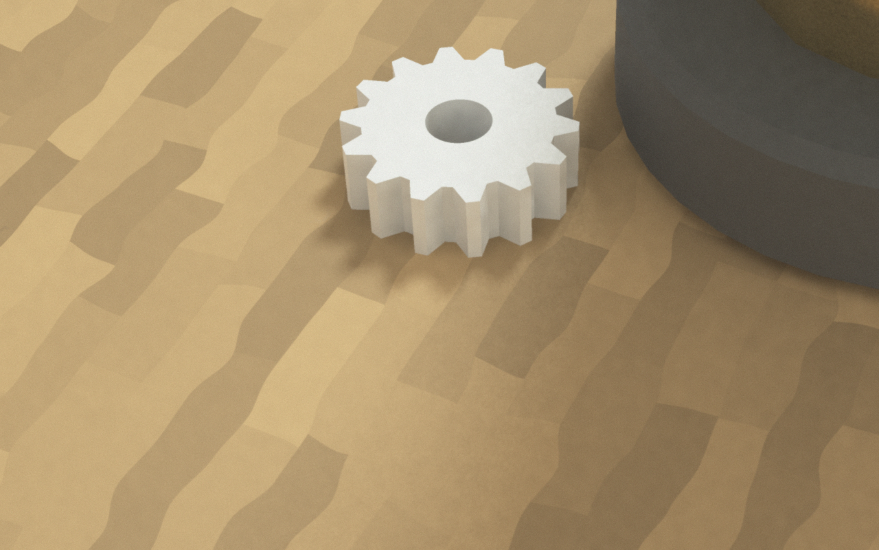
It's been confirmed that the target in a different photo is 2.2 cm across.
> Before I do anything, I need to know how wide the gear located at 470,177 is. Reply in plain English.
5.2 cm, roughly.
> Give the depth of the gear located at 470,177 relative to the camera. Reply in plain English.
That's 38.5 cm.
